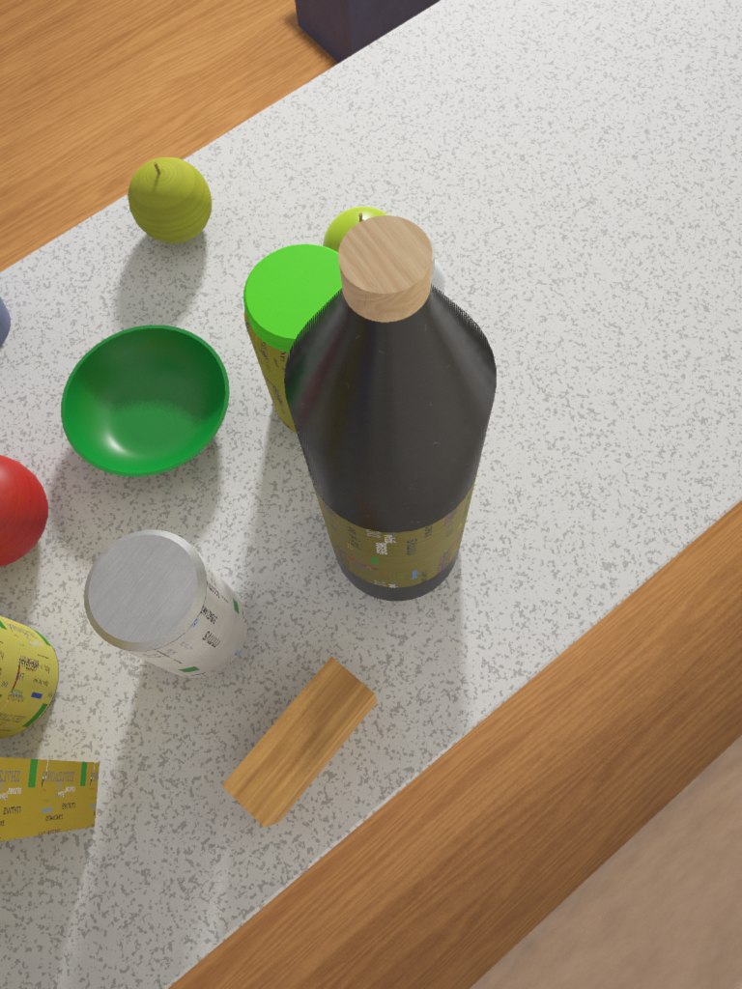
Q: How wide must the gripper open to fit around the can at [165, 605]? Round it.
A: approx. 6 centimetres
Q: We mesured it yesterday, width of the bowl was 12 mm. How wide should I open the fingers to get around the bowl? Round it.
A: 12 mm can't be right. It looks like about 12 centimetres.
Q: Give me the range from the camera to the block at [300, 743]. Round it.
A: approx. 44 centimetres
